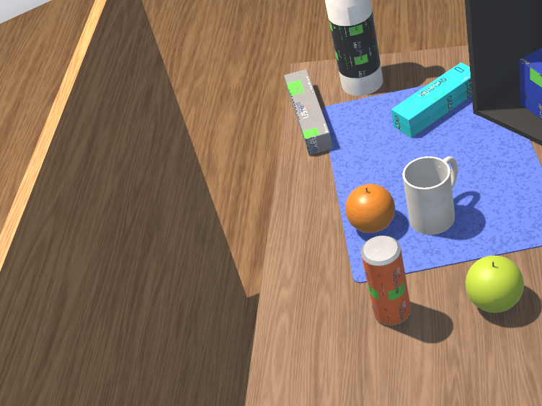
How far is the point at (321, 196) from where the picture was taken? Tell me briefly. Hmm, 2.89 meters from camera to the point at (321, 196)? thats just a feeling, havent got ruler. Looks like 1.52 meters.
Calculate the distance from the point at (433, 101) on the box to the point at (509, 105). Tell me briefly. Estimated: 0.13 meters.
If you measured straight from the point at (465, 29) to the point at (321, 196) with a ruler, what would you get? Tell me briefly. Roughly 1.61 meters in a straight line.
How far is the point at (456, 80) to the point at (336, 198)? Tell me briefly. About 0.3 meters apart.
